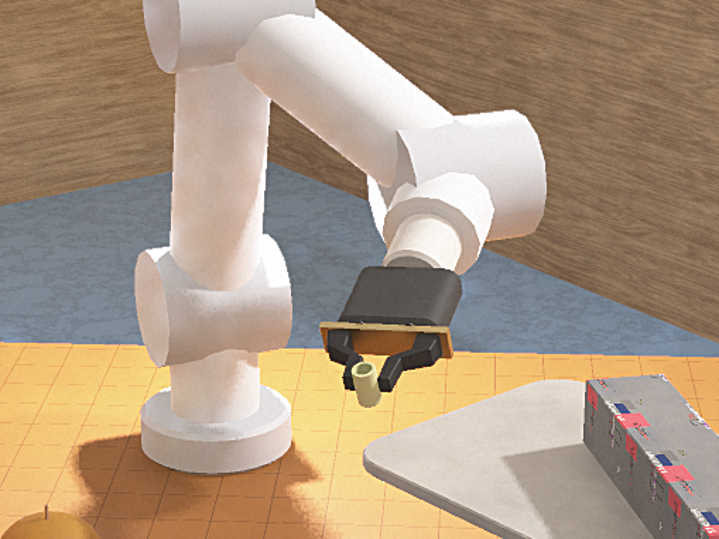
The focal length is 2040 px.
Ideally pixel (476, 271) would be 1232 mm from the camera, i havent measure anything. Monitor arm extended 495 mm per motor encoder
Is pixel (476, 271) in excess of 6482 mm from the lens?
No.
